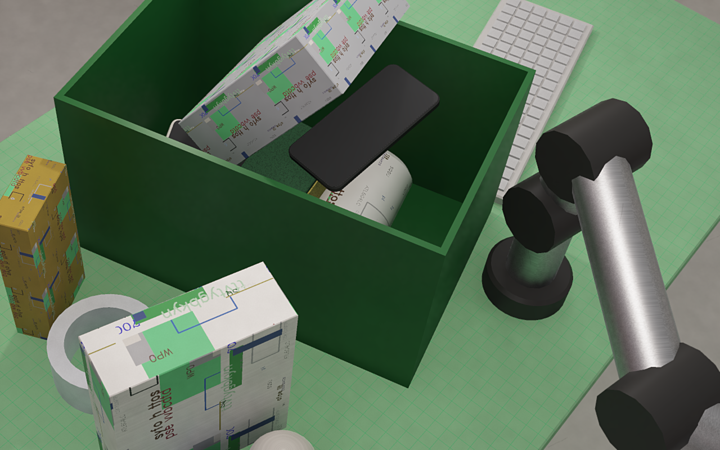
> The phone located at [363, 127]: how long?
14.8 centimetres
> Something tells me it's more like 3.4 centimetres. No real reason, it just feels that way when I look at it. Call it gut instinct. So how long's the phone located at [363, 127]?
14.8 centimetres
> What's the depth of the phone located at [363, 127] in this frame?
100.7 centimetres
